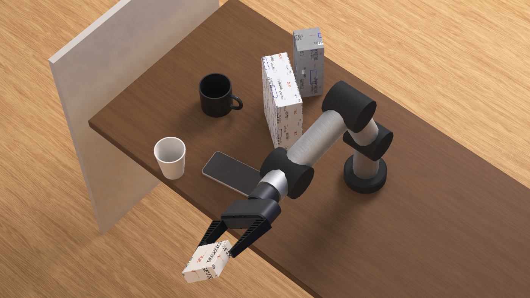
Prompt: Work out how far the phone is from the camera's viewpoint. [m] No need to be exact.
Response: 2.8

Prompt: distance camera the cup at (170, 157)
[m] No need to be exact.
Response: 2.8

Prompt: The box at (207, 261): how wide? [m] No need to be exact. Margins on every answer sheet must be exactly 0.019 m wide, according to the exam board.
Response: 0.1

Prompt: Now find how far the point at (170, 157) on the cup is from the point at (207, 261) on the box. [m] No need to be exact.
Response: 0.6

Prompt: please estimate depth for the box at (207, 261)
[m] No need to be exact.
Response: 2.2

